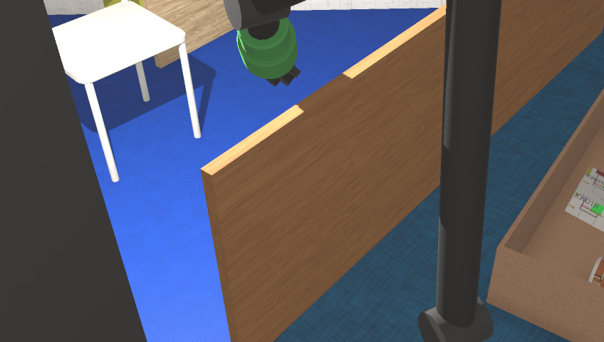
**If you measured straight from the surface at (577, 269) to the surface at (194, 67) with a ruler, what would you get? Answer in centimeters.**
The vector from the surface at (577, 269) to the surface at (194, 67) has a length of 239 cm.

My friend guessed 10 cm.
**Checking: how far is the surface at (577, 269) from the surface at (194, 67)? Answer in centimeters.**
Between the surface at (577, 269) and the surface at (194, 67), the distance is 239 cm.

